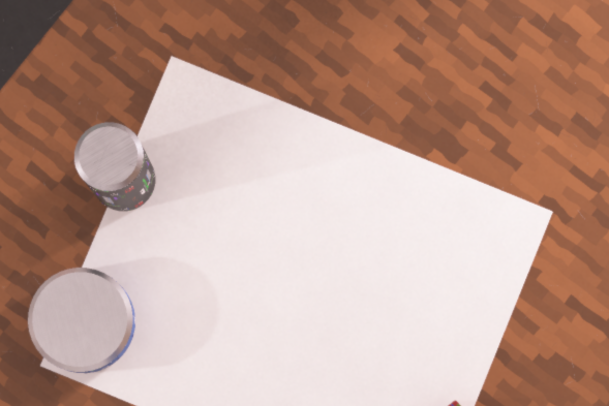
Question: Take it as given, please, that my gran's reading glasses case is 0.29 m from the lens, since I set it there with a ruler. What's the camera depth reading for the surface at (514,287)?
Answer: The distance from the camera to the surface at (514,287) is 1.59 m.

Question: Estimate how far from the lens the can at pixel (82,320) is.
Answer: The can at pixel (82,320) has a depth from the camera of 1.55 m.

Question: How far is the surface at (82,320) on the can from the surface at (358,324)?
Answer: Going straight from the surface at (82,320) on the can to the surface at (358,324) covers 0.23 m.

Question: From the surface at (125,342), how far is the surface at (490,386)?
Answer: The vector from the surface at (125,342) to the surface at (490,386) has a length of 0.3 m.

